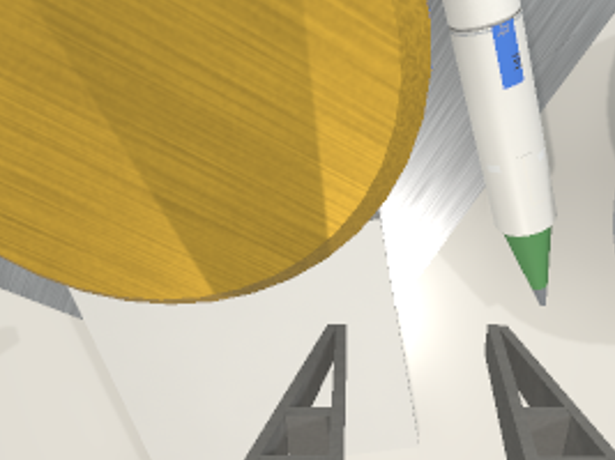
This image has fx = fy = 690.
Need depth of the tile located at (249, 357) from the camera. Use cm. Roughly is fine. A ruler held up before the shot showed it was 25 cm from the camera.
25 cm

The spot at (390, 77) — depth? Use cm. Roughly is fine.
about 8 cm

